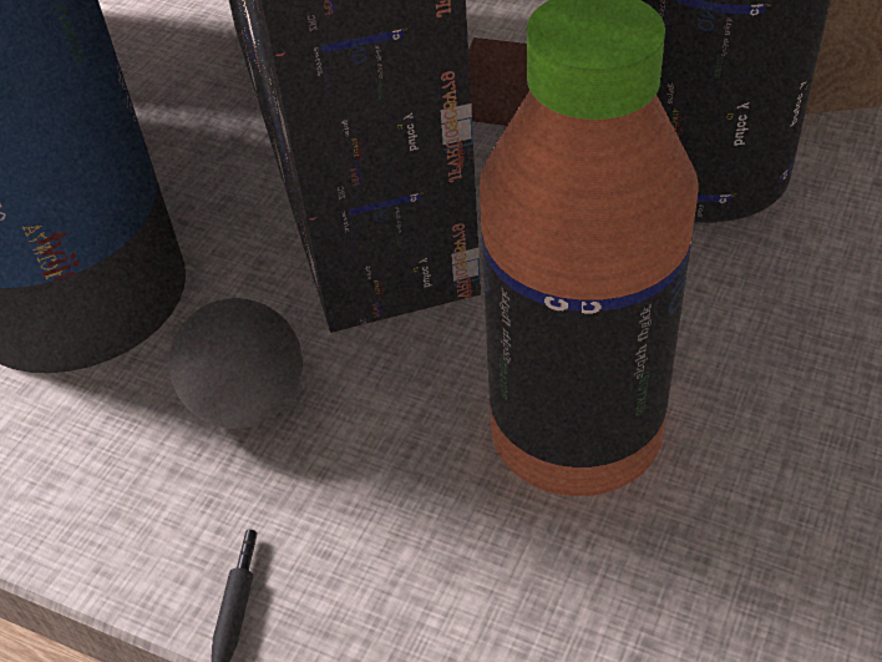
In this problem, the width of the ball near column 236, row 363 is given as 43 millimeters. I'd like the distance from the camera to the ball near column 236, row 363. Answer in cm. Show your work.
Actual size = 4.3 cm, as given
Edges: (170, 363), (302, 363)
Apparent size = 302 - 170 = 132 px
Focal length ≈ 1120 px
Distance = focal length · actual size / apparent size = 1120 · 4.3 / 132 = 36.5 cm
